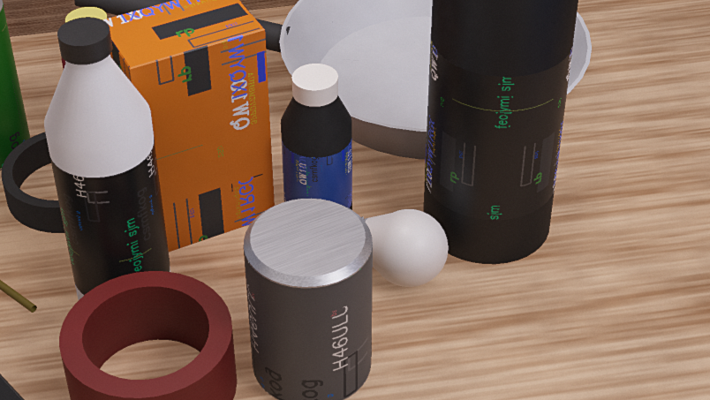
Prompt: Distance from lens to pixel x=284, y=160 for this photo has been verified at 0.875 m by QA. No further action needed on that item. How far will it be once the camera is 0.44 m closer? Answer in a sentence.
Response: That comes to 0.435 m.

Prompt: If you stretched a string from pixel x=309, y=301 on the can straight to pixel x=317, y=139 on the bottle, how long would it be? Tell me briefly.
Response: Straight line: 0.157 m.

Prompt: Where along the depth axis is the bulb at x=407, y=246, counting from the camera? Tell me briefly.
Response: Depth: 0.833 m.

